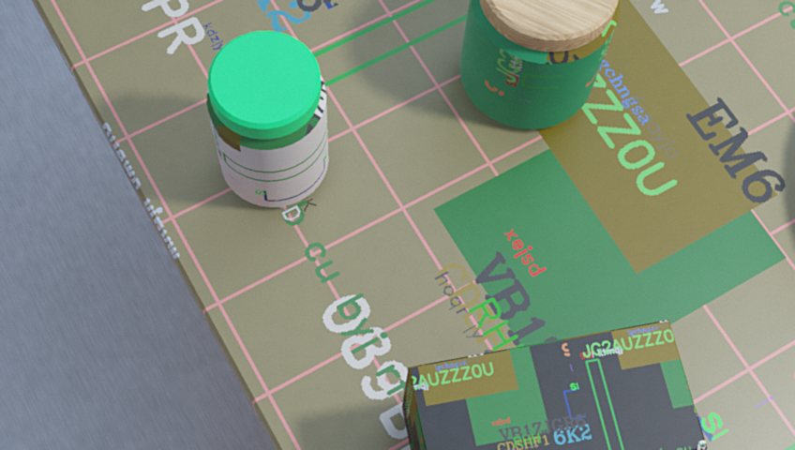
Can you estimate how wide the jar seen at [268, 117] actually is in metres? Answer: The true width of the jar seen at [268, 117] is 0.059 m.
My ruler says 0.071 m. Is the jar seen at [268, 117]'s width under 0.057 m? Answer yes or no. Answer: No
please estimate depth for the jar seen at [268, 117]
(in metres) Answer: The jar seen at [268, 117] has a depth from the camera of 0.701 m.
